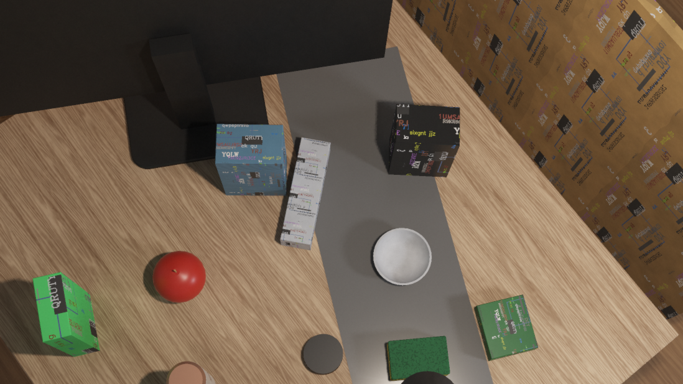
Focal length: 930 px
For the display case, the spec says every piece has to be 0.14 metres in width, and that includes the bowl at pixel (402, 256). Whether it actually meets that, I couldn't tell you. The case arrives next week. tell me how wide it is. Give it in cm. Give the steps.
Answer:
Depth ≈ 144.5 cm
Edge pixels: (382, 276), (422, 236)
Size in the image = √((422 − 382)² + (276 − 236)²) = 57 px
True size = depth × size in the image / focal length = 144.5 × 57 / 930 = 8.9 cm
